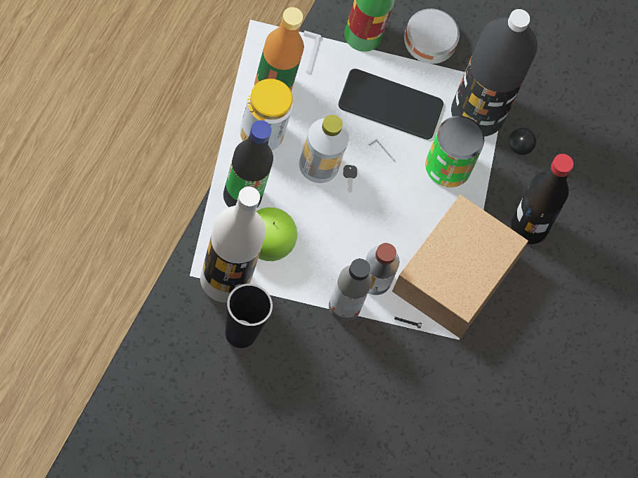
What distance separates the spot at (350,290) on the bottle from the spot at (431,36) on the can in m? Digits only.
0.51
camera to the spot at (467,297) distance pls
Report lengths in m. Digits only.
4.04
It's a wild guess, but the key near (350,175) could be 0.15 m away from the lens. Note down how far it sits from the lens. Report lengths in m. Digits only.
4.17
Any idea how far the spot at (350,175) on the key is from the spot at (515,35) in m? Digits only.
0.37
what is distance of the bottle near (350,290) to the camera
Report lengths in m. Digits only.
3.97
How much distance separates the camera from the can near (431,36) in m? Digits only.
4.25
